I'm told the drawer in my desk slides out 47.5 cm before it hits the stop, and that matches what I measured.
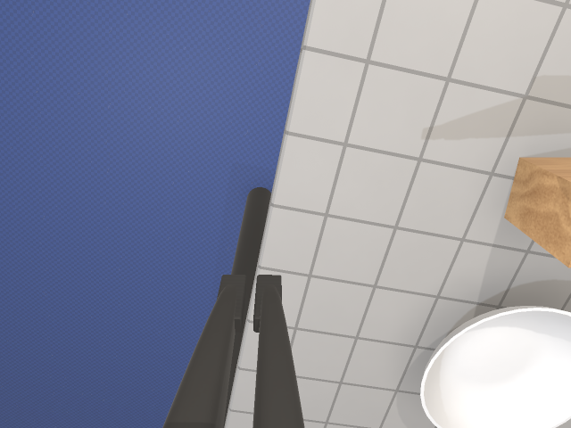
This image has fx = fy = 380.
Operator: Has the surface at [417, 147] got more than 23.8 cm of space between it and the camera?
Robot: yes
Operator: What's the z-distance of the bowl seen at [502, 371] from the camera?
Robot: I'd estimate 37.3 cm.
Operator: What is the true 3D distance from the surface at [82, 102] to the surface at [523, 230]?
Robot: Looks like 124.6 cm.
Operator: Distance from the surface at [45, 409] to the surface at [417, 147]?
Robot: Somewhere around 205.4 cm.
